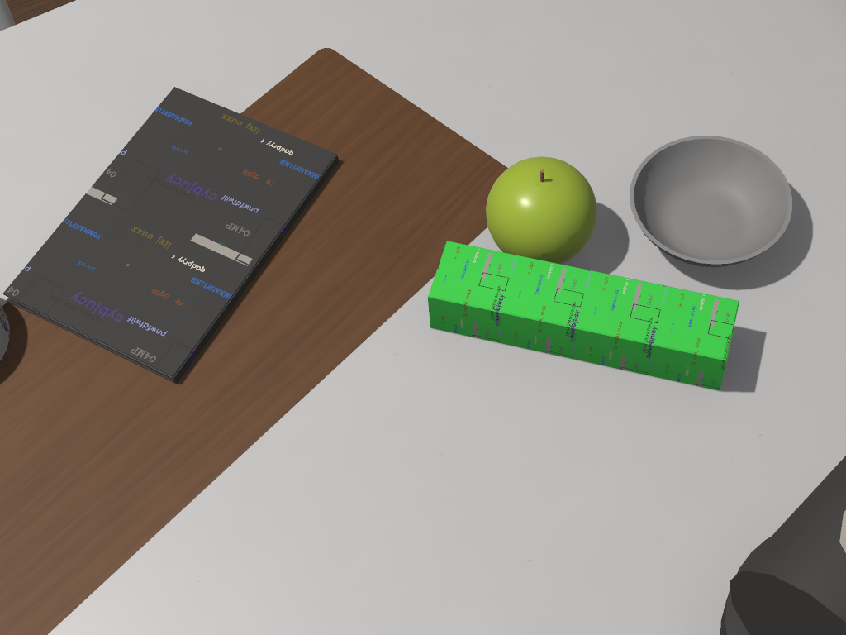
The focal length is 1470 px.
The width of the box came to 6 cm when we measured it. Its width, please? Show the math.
Actual span = 6.0 cm, as given
No estimate is needed, so the answer is 6.0 cm.
